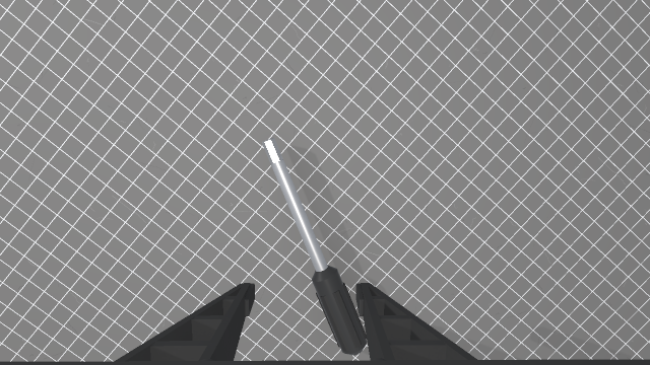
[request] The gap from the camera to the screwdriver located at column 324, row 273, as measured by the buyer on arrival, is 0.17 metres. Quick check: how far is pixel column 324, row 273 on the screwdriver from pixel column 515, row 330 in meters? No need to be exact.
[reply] approximately 0.09 metres
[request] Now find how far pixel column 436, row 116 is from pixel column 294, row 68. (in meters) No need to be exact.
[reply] approximately 0.06 metres
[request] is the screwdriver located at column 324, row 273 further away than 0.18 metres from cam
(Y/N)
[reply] N
